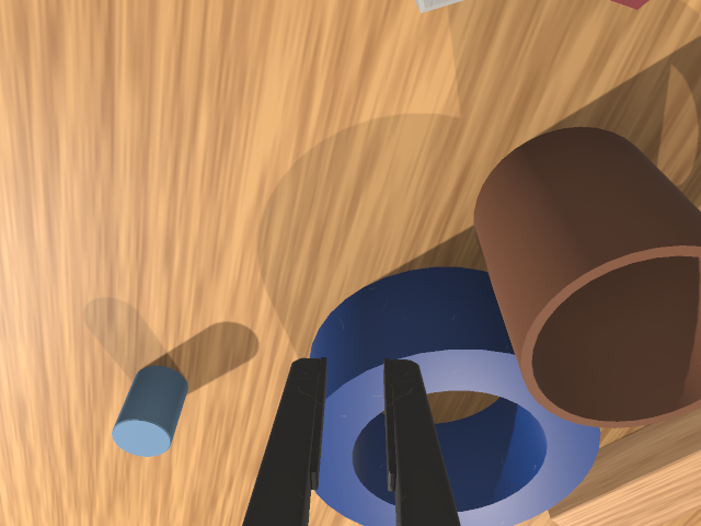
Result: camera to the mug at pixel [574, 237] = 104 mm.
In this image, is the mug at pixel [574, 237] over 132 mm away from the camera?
No.

